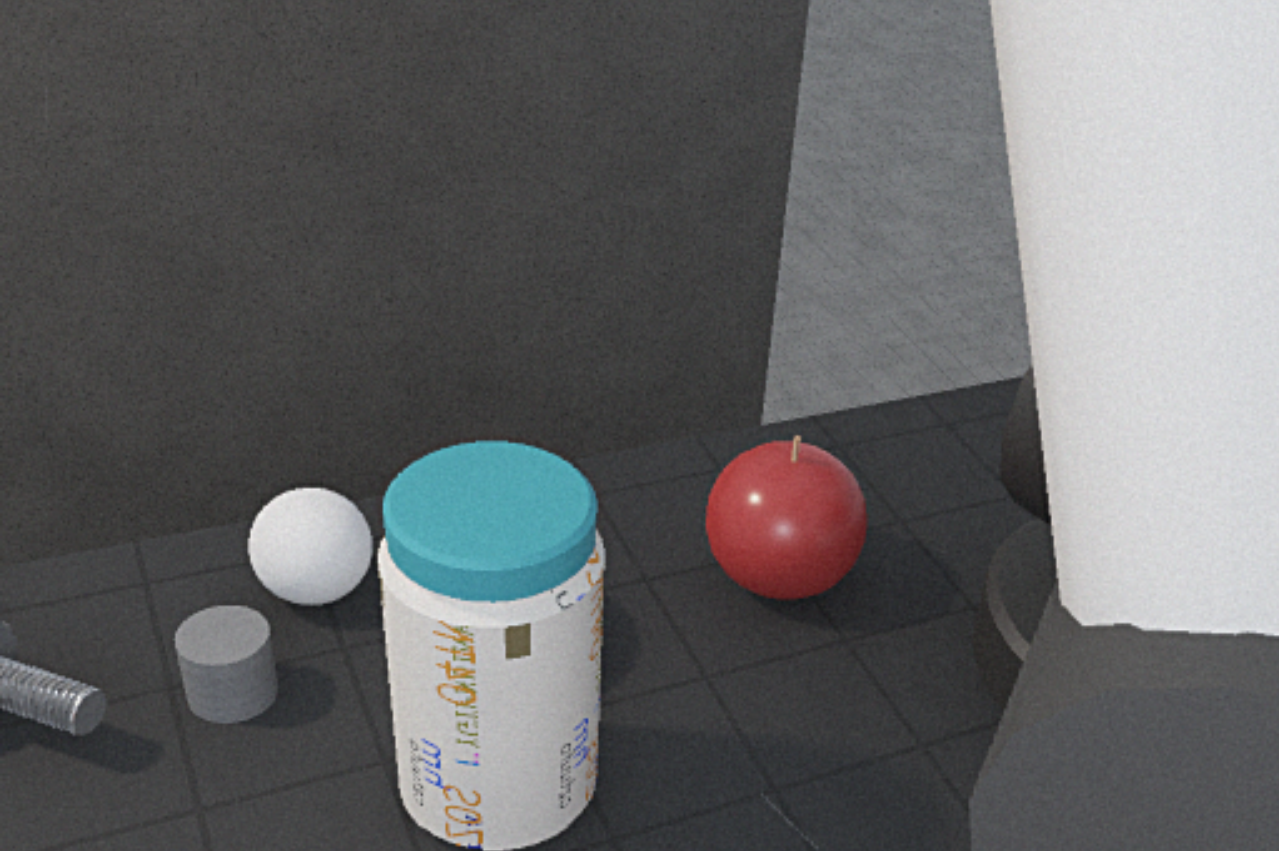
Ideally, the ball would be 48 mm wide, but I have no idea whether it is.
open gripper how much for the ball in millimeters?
41 mm
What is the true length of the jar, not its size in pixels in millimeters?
127 mm
